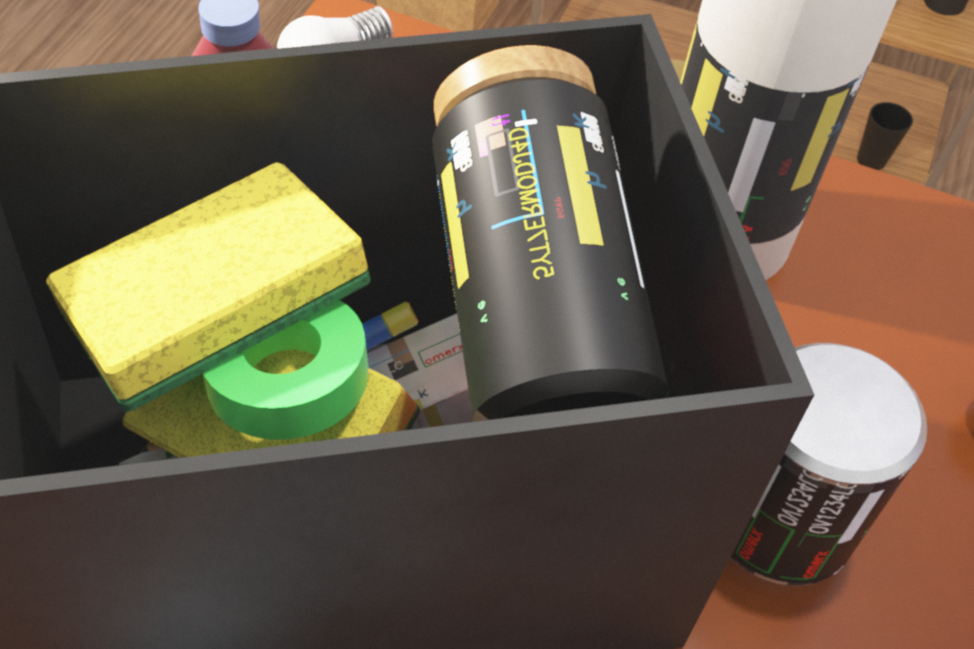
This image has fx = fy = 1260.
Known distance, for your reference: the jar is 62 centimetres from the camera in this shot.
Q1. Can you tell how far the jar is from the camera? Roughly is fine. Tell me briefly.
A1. 62 centimetres.

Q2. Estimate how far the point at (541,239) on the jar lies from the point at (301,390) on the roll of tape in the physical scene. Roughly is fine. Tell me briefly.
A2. 15 centimetres

